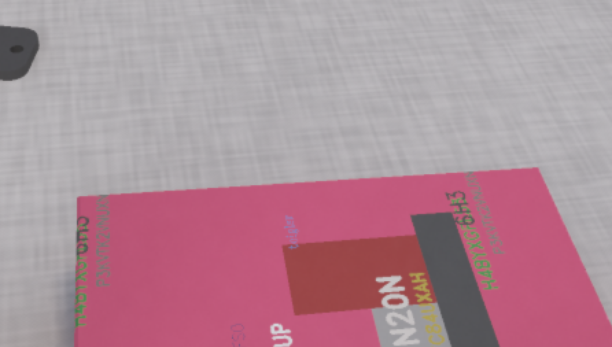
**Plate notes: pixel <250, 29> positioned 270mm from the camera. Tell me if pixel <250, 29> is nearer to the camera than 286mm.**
yep

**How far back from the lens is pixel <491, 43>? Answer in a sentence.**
Measured from the camera, pixel <491, 43> is 272mm away.

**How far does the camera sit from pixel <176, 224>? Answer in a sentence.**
The distance from the camera to pixel <176, 224> is 173mm.

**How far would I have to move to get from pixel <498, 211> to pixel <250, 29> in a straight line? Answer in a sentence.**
From pixel <498, 211> to pixel <250, 29> it is 114mm.

